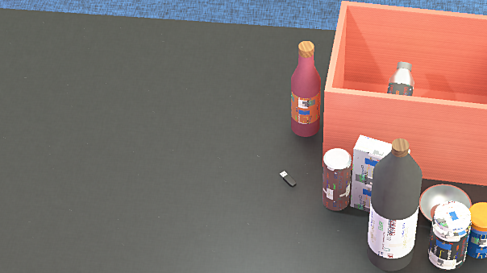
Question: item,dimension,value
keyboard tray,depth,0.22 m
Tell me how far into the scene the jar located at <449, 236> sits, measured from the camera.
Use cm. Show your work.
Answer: Real span ≈ 6.8 cm
Edge pixels: (431, 233), (467, 238)
Span in the image = √((467 − 431)² + (238 − 233)²) = 36 px
Focal length ≈ 1240 px
Depth = focal length × real span / span in the image = 1240 × 6.8 / 36 = 234.2 cm
